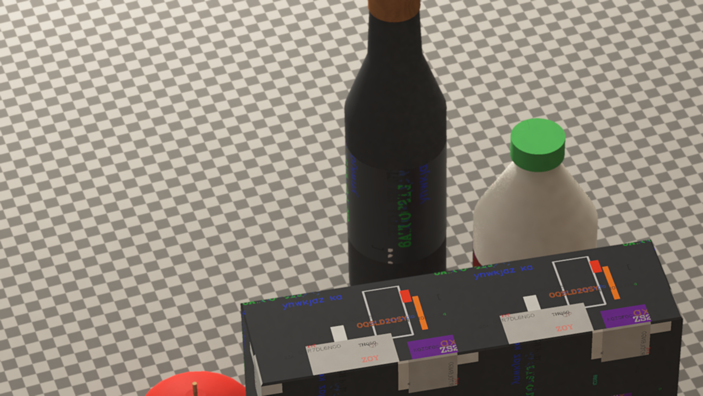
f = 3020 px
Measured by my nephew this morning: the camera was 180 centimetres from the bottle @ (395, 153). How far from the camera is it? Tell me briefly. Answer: 180 centimetres, as you mentioned.
